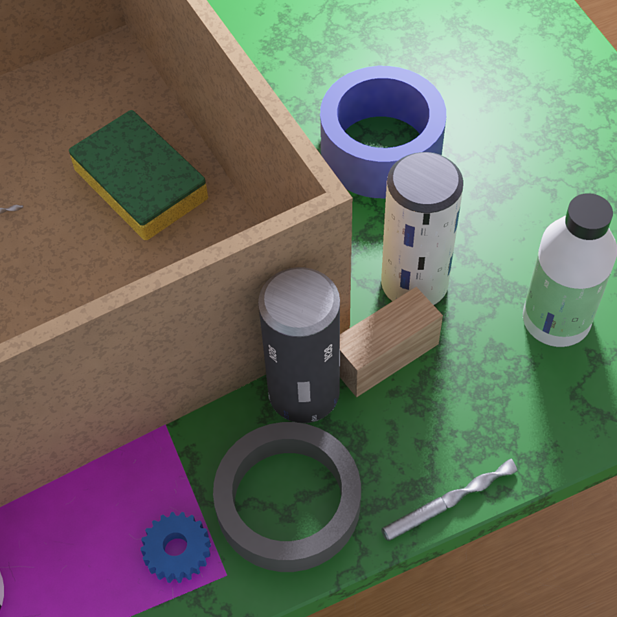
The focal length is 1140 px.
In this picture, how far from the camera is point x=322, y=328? 0.729 meters.
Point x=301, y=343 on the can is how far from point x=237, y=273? 0.061 meters.
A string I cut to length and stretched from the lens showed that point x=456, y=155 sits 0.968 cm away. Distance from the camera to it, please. About 0.968 meters, going by the photo. Is 0.968 cm a typo?
